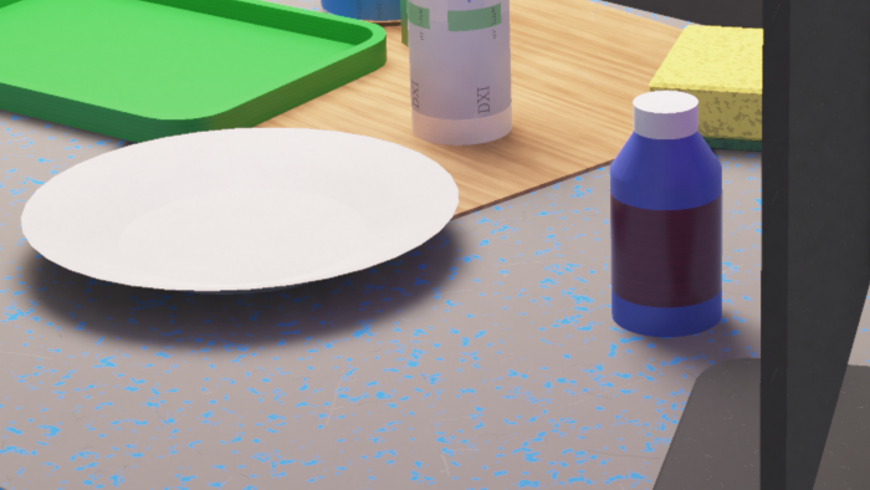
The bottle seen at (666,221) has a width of 0.05 m.
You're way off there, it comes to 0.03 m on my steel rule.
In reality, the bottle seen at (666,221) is 0.03 m wide.
